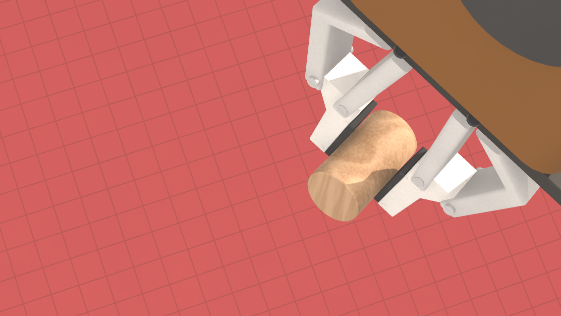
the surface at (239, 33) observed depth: 150.1 centimetres.
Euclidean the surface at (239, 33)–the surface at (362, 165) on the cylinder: 101.2 centimetres.
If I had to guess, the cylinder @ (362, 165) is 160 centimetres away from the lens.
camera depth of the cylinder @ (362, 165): 50.2 centimetres.
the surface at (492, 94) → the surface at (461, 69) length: 1.3 centimetres.
